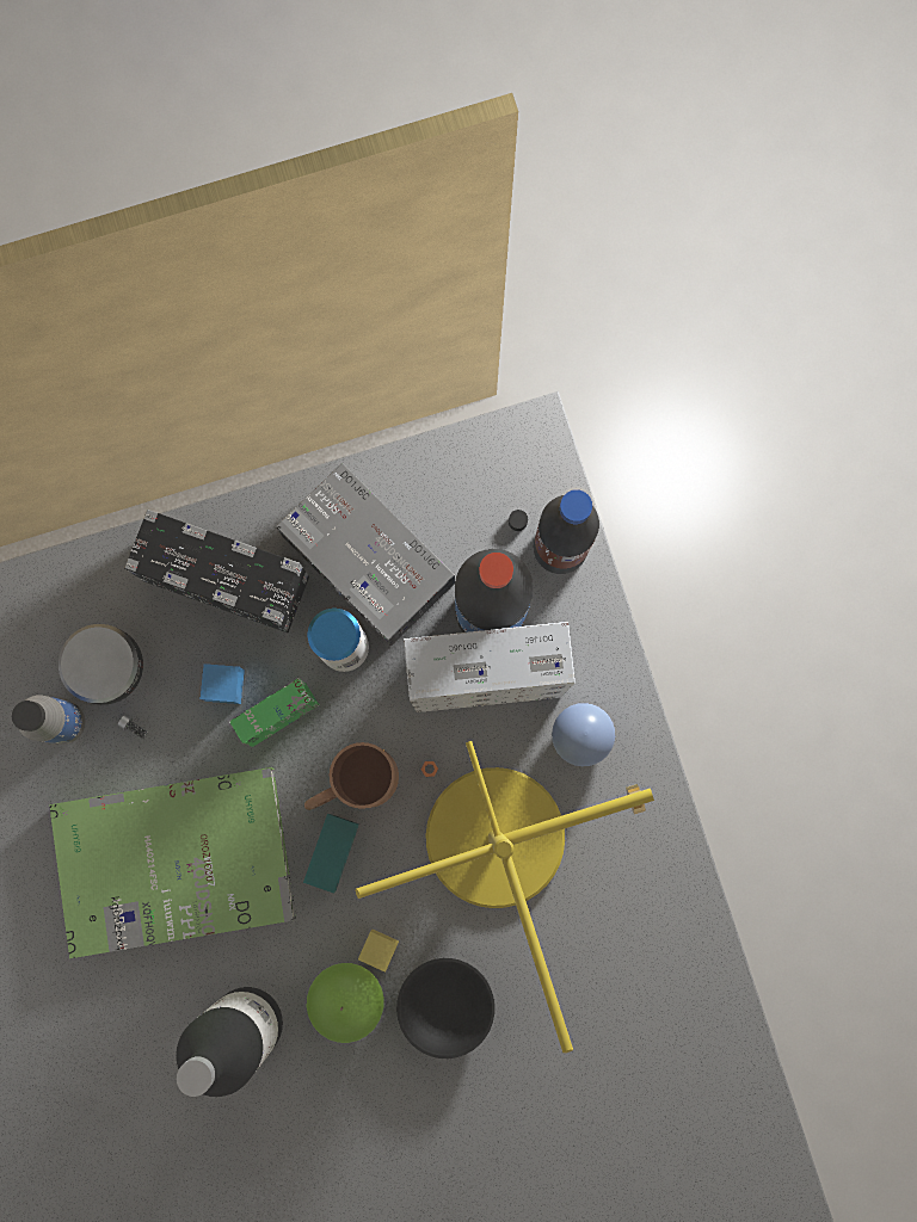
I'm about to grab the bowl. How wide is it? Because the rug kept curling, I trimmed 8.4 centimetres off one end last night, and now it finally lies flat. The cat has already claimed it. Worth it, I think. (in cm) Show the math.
Distance from the camera ≈ 151.5 cm
Edge pixels: (397, 1008), (493, 1008)
Apparent size = 493 - 397 = 96 px
Focal length ≈ 1460 px
Real size = distance from the camera × apparent size / focal length = 151.5 × 96 / 1460 = 10.0 cm
